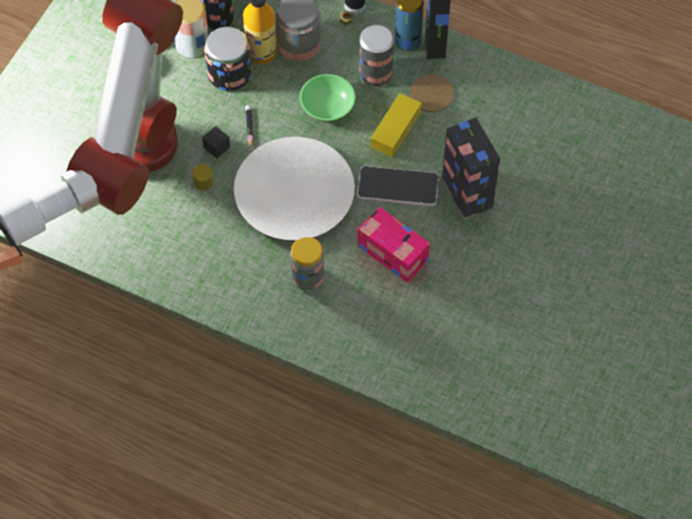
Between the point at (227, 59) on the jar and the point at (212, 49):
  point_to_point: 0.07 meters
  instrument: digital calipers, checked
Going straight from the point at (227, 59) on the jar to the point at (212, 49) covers 0.07 meters.
